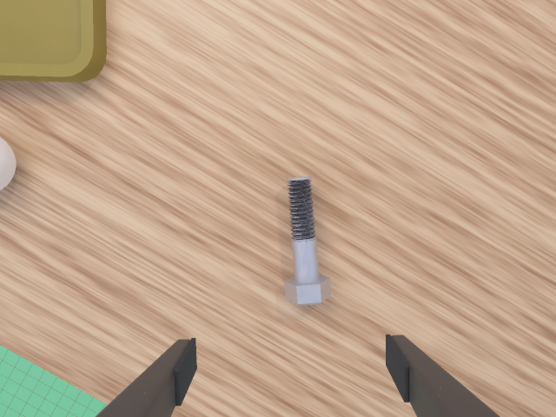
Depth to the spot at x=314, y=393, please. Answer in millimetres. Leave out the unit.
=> 302
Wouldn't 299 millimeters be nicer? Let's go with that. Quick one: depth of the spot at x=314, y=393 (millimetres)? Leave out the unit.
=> 302
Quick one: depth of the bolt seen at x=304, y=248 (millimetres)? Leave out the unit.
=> 269
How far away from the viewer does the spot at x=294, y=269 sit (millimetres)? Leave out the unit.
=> 276
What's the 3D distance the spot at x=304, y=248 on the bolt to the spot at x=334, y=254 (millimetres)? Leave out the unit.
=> 30
